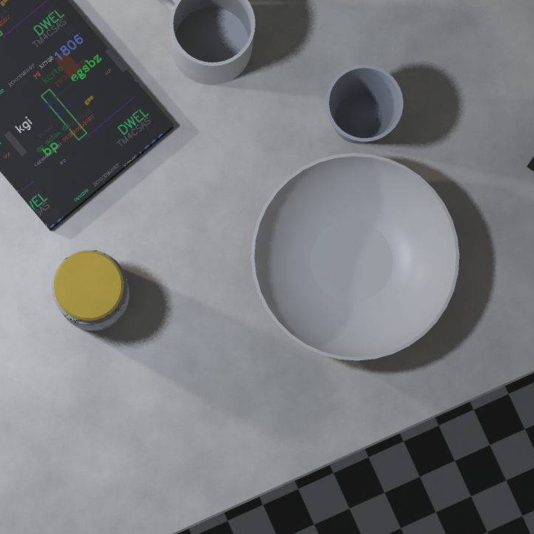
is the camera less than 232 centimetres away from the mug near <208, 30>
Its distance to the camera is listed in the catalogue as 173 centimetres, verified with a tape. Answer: yes
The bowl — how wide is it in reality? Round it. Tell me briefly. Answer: 13 centimetres
